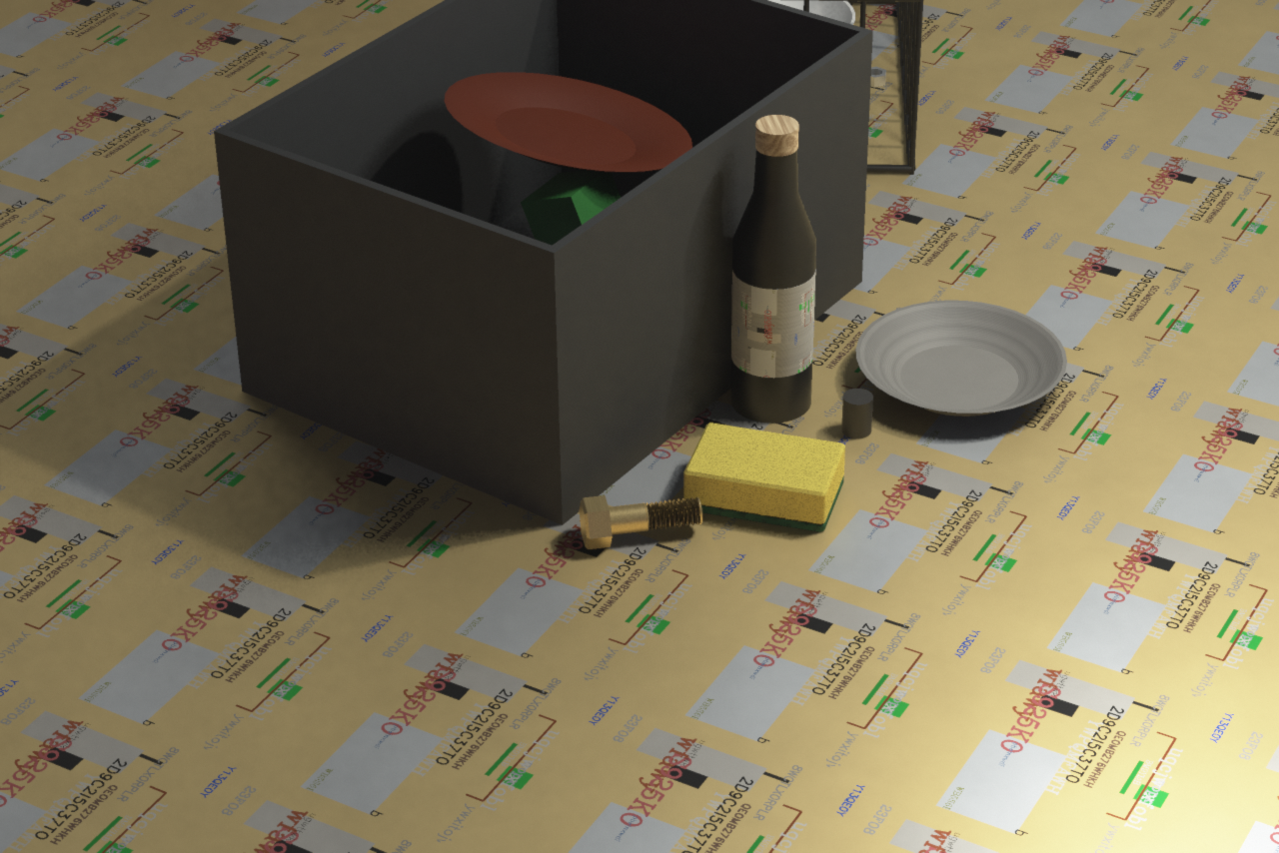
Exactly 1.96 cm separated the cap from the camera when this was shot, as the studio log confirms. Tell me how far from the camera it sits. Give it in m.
I think there's been a mix-up: it looks like 1.96 metres, not 1.96 cm.
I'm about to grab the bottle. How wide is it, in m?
0.06 metres, roughly.
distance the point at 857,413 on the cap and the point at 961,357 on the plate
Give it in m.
Around 0.14 metres, point to point.
